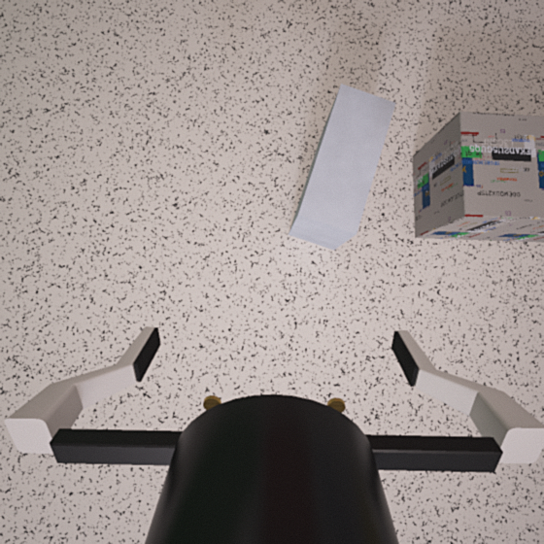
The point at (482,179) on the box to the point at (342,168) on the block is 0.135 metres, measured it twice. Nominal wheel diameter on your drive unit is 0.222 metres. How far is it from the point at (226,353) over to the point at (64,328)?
0.185 metres.
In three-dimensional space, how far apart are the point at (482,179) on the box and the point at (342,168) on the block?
0.135 metres.
